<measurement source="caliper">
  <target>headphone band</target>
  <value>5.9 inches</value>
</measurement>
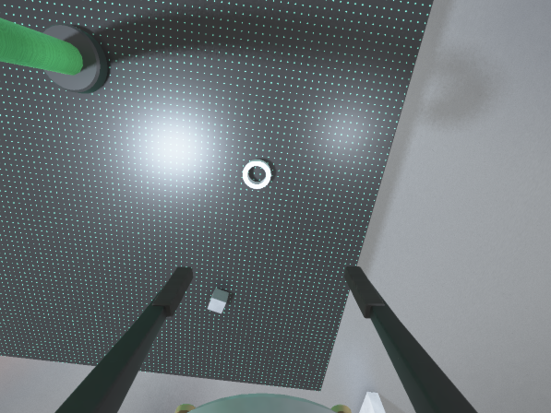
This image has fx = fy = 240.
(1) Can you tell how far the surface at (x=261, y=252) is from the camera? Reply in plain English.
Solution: I'd estimate 18.6 inches.
